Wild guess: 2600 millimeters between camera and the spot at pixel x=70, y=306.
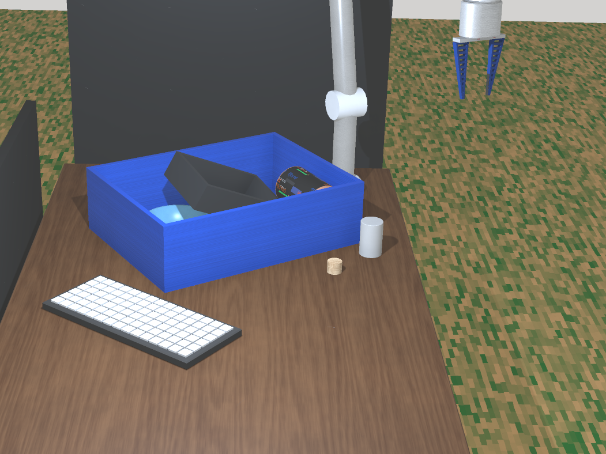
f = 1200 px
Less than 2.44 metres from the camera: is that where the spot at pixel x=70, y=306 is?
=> yes
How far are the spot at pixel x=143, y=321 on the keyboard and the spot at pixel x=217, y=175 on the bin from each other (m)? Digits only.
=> 0.45
